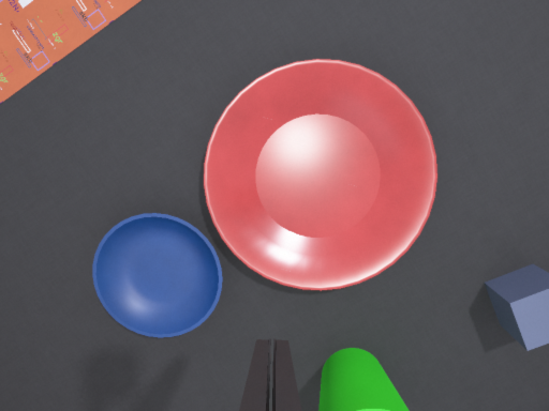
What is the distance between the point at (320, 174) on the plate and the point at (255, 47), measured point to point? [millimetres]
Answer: 113
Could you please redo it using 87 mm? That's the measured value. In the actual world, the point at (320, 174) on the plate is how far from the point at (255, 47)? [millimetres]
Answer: 87
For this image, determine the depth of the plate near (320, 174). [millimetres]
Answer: 262
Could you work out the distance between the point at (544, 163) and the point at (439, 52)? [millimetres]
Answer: 95
